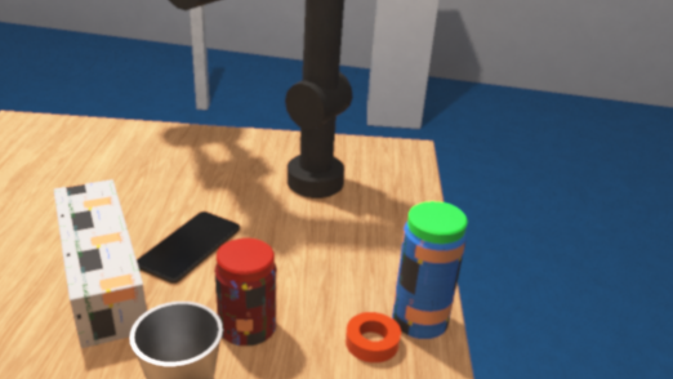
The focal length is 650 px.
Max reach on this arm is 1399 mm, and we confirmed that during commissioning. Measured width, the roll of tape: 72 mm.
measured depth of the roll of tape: 861 mm.
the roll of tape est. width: 72 mm.
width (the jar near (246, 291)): 78 mm.
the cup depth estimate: 828 mm.
